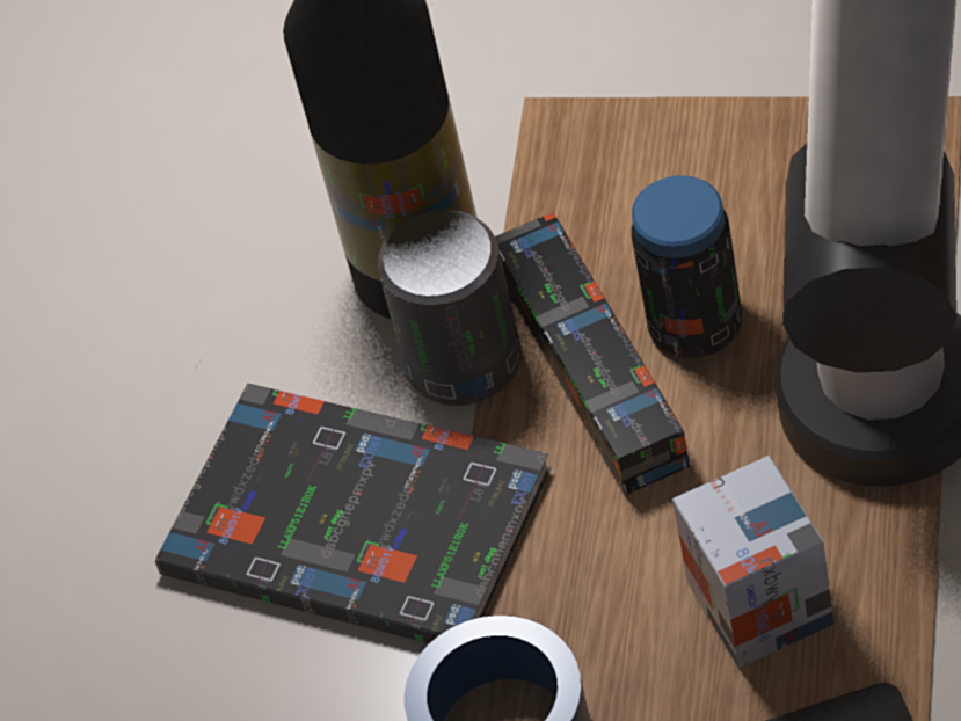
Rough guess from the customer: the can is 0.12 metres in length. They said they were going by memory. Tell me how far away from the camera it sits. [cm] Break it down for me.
Actual size ≈ 12.6 cm
Edges: (425, 212), (477, 402)
Size in pixels = √((477 − 425)² + (402 − 212)²) = 197 px
Focal length ≈ 3430 px
Distance = focal length × actual size ÷ size in pixels = 3430 × 12.6 ÷ 197 = 219.4 cm
